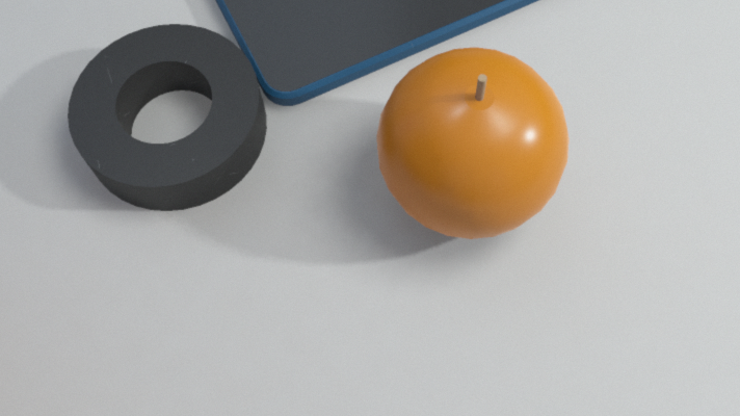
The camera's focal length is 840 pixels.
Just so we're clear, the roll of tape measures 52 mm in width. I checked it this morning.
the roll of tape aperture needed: 52 mm
